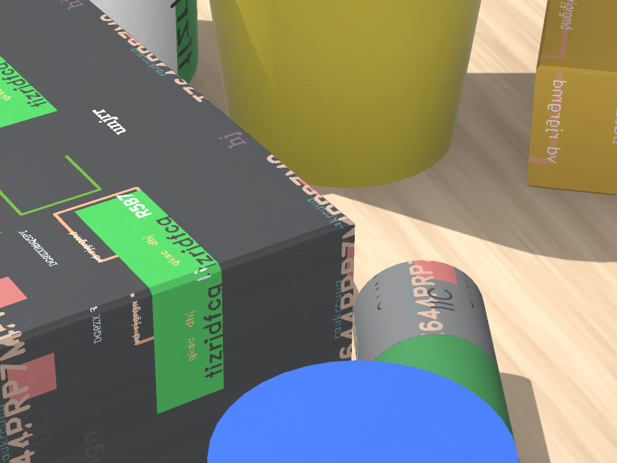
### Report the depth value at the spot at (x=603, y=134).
It's 42.9 cm away.

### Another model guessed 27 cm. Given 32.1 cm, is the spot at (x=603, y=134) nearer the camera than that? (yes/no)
no

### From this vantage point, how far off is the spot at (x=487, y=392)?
Somewhere near 34.2 cm.

